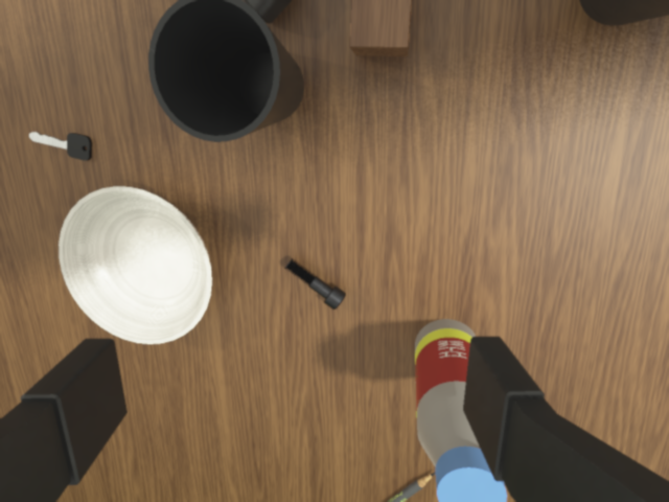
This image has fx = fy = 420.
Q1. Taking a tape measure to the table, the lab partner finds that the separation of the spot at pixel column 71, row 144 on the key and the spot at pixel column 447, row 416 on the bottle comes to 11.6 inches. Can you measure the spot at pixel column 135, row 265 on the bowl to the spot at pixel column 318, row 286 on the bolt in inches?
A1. 5.5 inches.

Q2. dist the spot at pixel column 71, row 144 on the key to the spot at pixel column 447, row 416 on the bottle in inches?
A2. 11.6 inches.

